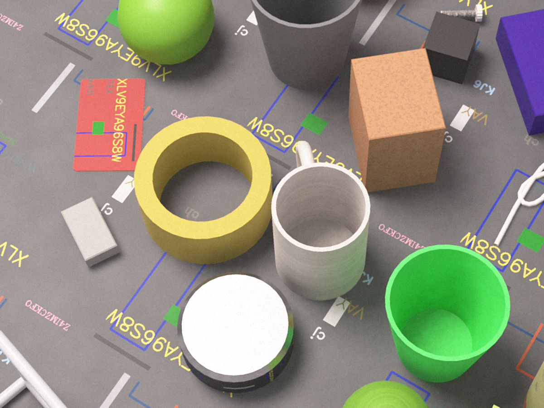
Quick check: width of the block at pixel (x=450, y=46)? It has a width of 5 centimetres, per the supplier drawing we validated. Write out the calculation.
Physical span ≈ 5.0 cm (from the question)
Answer: 5.0 cm
